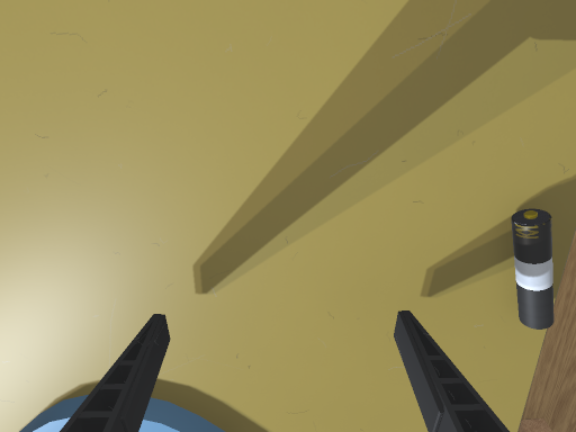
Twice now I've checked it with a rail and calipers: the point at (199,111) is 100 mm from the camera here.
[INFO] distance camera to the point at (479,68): 95 mm
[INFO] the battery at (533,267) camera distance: 112 mm
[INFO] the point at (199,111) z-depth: 100 mm
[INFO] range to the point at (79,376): 146 mm
